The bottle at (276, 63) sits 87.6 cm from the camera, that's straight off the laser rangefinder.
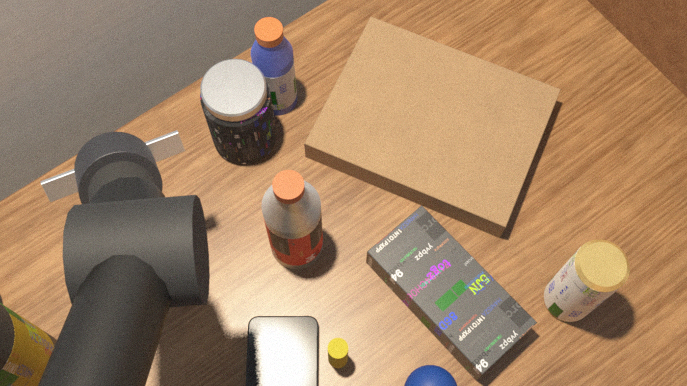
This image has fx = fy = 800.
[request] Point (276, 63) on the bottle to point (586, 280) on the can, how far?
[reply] About 39.5 cm
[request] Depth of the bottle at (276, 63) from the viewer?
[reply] 87.6 cm
